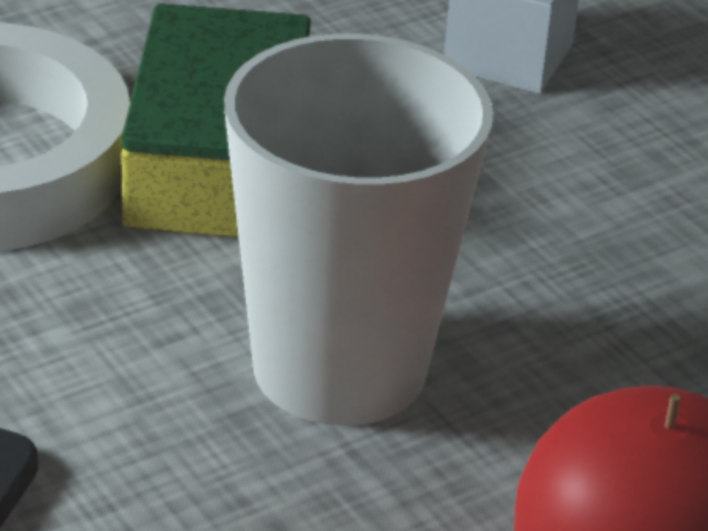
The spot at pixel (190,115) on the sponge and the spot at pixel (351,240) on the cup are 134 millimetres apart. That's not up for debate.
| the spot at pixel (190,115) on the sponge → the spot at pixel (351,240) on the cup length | 134 millimetres |
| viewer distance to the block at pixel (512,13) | 850 millimetres |
